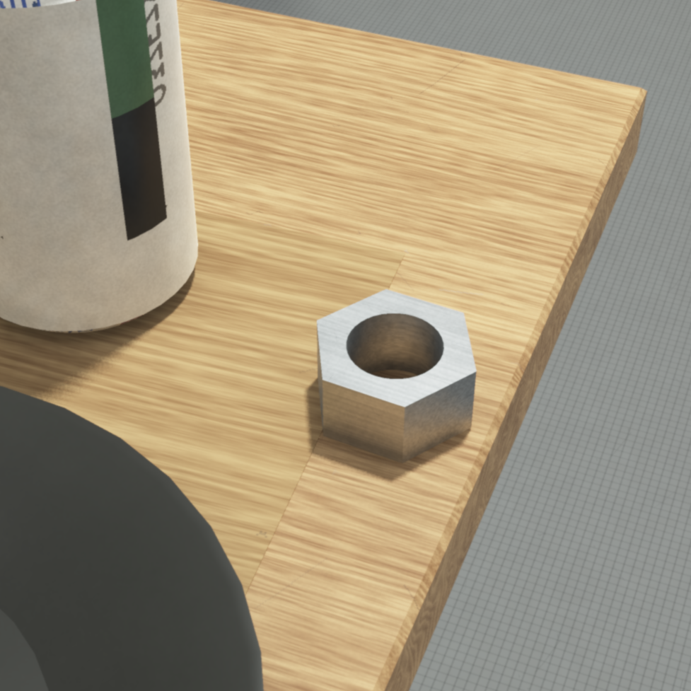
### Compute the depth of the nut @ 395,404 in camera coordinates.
approx. 0.34 m

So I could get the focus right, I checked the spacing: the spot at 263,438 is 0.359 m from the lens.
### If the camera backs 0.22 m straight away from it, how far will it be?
0.579 m

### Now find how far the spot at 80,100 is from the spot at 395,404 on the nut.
approx. 0.105 m

